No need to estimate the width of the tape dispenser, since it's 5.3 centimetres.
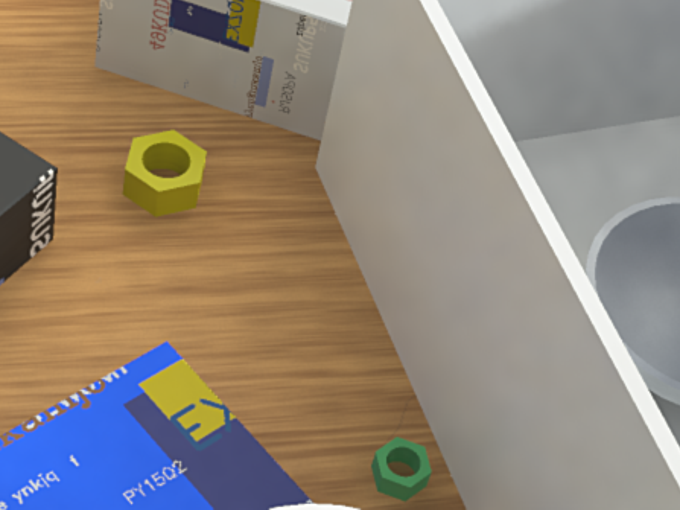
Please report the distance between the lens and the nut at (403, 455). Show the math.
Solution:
True size ≈ 1.8 cm
Edges: (373, 459), (427, 478)
Size in pixels = √((427 - 373)² + (478 - 459)²) = 57 px
Focal length ≈ 1700 px
Depth = focal length × true size / size in pixels = 1700 × 1.8 / 57 = 53.7 cm
